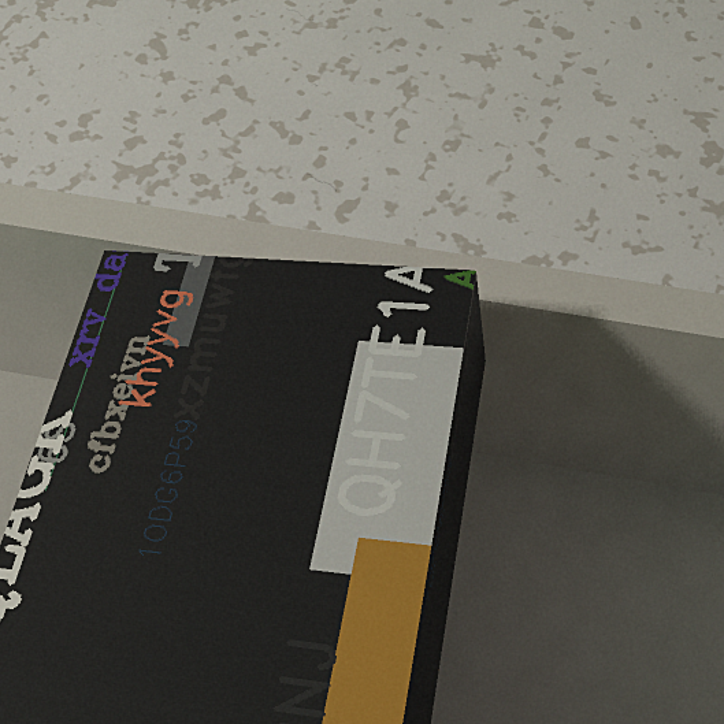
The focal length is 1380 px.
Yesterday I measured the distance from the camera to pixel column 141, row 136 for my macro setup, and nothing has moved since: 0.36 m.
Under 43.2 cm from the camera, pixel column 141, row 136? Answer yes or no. Yes.
